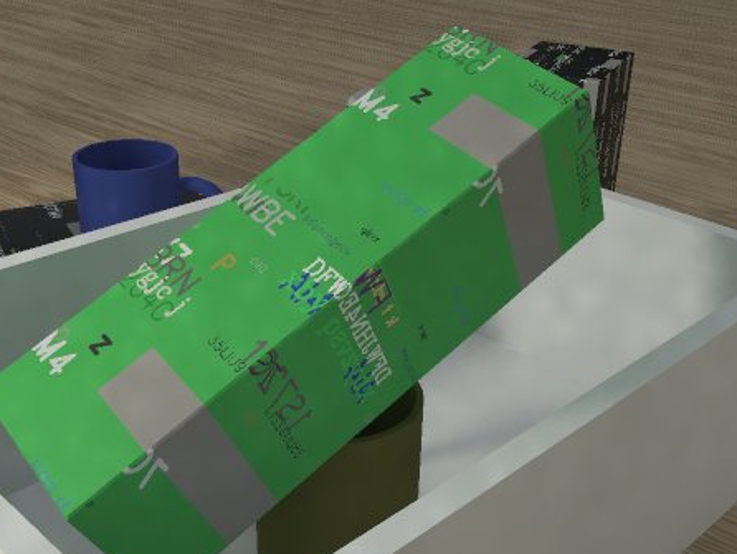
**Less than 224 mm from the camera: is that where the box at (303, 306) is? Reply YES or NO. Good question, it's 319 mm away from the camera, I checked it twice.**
NO

